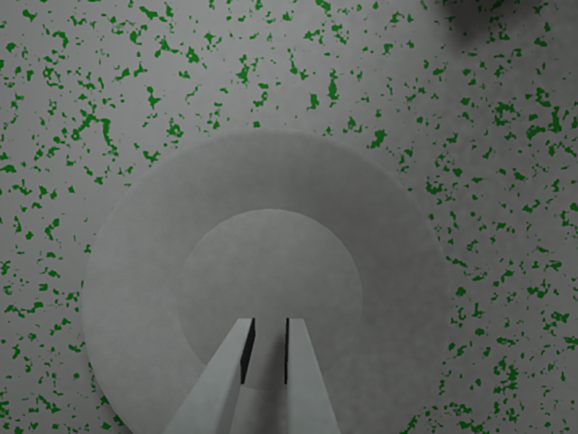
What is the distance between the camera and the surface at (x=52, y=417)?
approx. 7 inches
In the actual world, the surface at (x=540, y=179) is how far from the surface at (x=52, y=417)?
approx. 11.2 inches
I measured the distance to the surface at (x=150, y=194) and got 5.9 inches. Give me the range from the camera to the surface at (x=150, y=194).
5.9 inches
